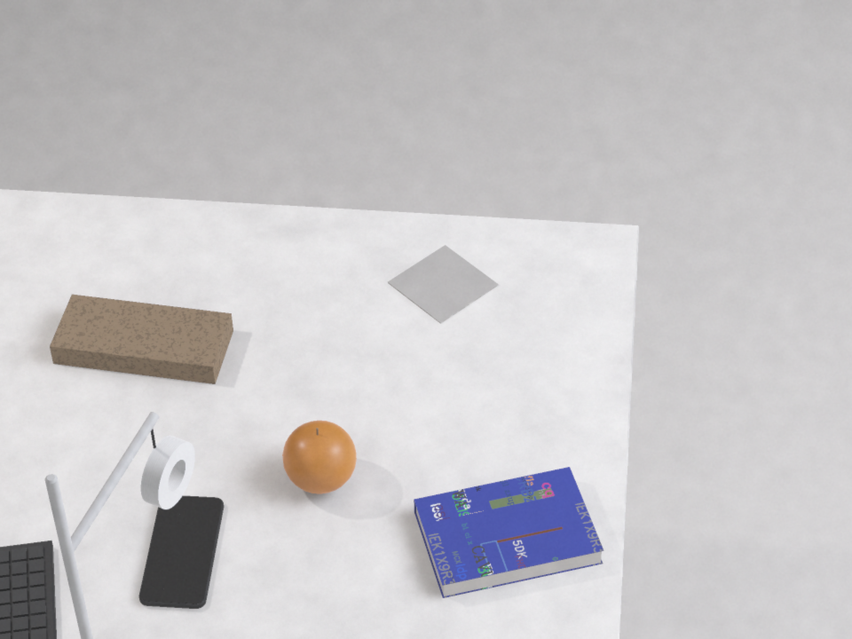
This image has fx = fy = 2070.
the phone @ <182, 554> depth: 2.29 m
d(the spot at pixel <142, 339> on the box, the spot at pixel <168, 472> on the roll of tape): 0.59 m
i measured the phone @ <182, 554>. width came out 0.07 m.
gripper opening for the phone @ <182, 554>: 0.07 m
